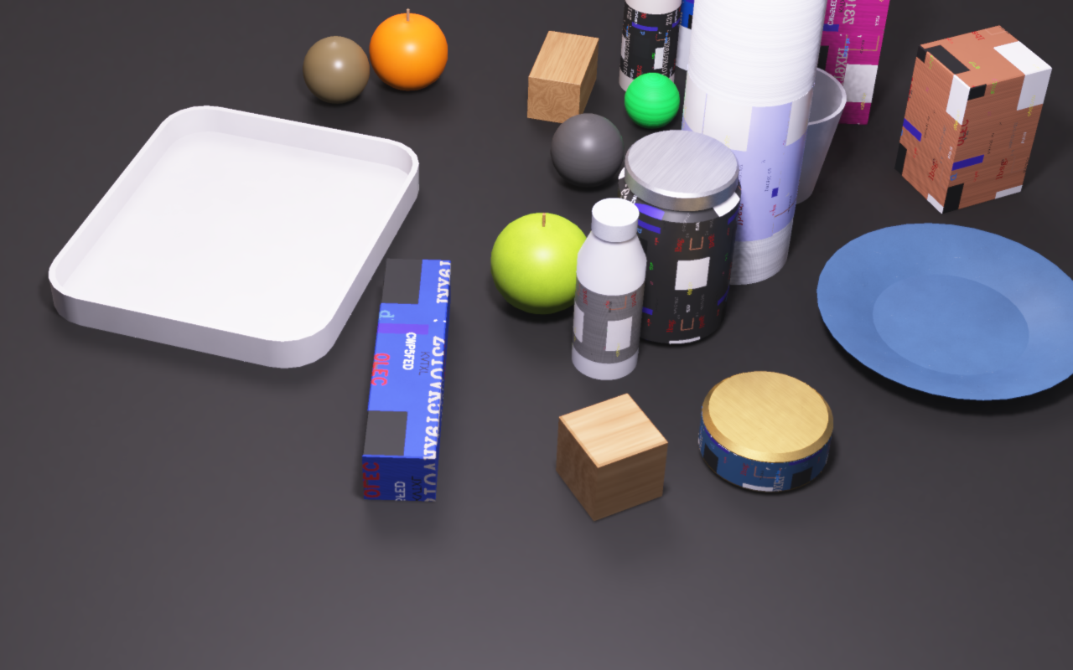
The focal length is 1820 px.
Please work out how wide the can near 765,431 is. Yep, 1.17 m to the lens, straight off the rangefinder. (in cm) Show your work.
Depth = 117.0 cm (as stated)
Edges: (701, 421), (830, 442)
Size in the image = sqrt((830 - 701)**2 + (442 - 421)**2) = 131 px
Real size = depth * size in the image / focal length = 117.0 * 131 / 1820 = 8.4 cm
